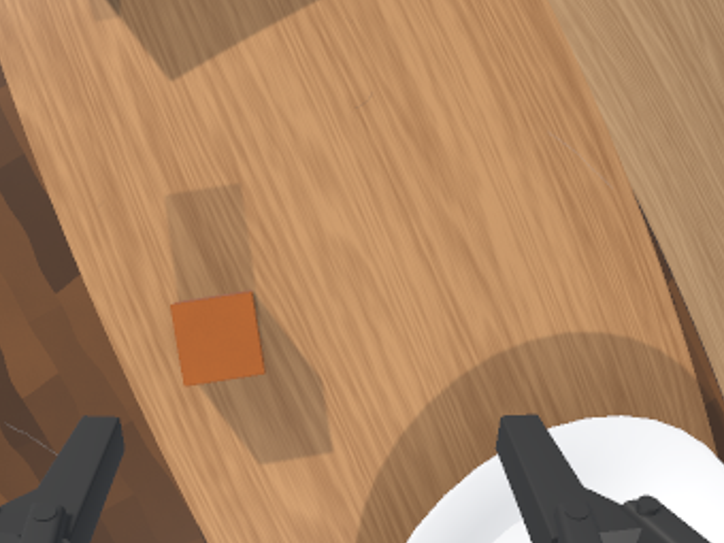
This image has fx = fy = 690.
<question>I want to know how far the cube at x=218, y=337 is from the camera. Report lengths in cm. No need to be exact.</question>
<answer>Somewhere near 22 cm.</answer>
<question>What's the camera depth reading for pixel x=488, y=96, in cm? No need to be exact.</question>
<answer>Depth: 26 cm.</answer>
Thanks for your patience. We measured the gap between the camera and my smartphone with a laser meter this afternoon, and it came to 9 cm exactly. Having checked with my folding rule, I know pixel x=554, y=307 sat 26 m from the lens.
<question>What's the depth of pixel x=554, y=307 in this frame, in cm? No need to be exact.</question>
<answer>I think there's been a mix-up: it looks like 26 cm, not 26 m.</answer>
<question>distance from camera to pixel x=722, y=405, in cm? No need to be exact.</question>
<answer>Somewhere near 28 cm.</answer>
